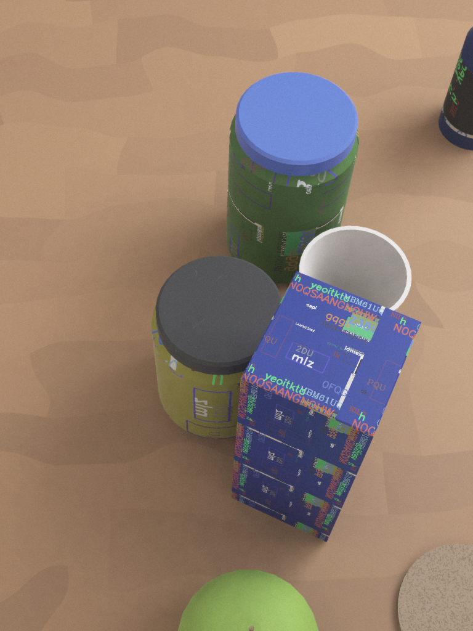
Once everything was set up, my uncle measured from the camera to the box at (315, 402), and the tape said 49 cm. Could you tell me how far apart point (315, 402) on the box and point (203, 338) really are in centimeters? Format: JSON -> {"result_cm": 13.6}
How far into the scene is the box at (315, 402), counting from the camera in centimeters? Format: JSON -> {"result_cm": 49}
